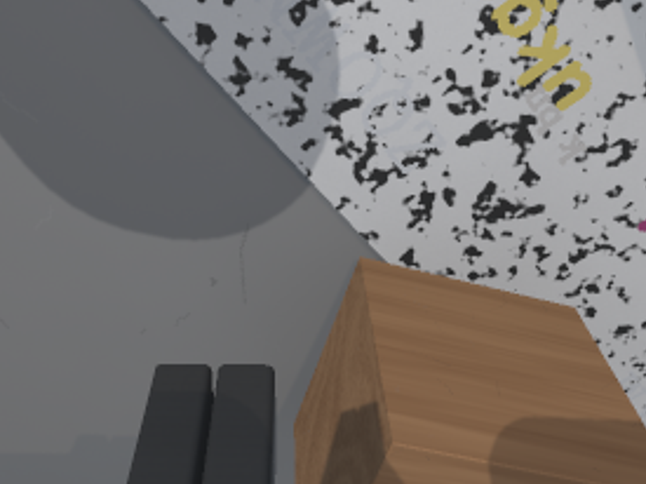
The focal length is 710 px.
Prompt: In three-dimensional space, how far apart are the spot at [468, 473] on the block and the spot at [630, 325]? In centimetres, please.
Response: 7.9

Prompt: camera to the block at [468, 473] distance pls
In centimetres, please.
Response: 12.5

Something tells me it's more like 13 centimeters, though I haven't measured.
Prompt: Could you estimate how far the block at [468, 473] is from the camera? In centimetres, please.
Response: 12.5

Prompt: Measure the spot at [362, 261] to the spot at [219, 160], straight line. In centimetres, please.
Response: 4

